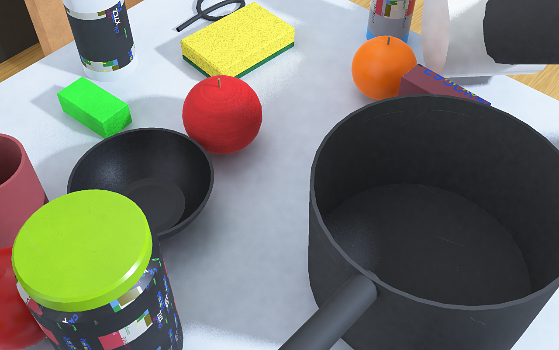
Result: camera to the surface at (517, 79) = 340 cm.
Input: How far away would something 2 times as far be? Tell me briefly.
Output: That would be 680 cm.
